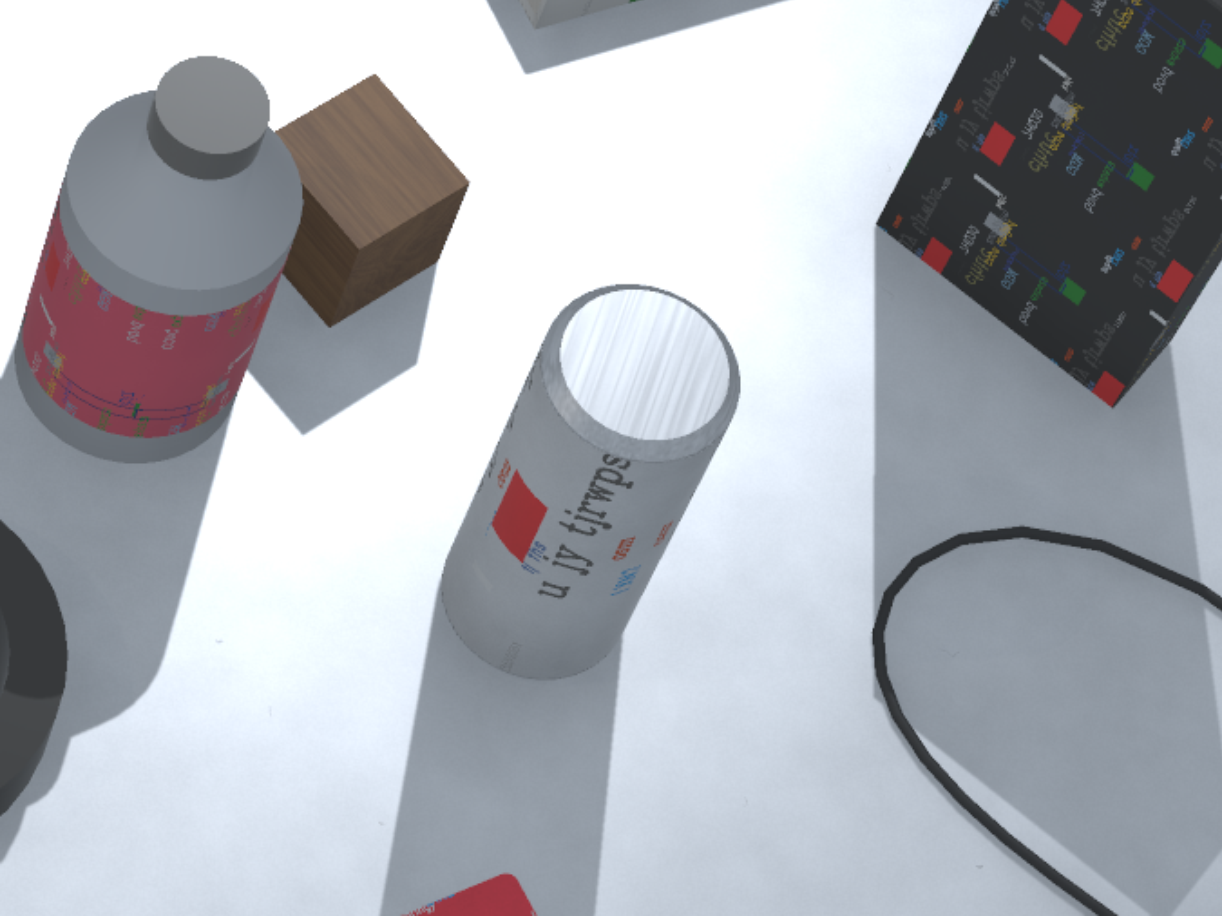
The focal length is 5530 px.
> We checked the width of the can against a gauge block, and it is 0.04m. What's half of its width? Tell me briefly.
Going by the figure you gave, it's 0.02m.
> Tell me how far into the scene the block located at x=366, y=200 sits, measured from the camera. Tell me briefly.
That's 1.19m.
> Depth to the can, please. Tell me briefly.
It's 1.1m away.
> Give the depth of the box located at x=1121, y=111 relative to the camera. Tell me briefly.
That's 1.19m.
